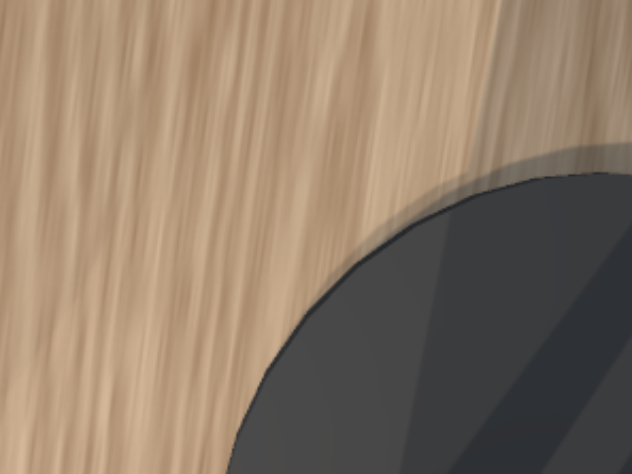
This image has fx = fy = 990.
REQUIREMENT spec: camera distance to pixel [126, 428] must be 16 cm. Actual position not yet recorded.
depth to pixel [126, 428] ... 12.3 cm
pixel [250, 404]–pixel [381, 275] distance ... 2.3 cm
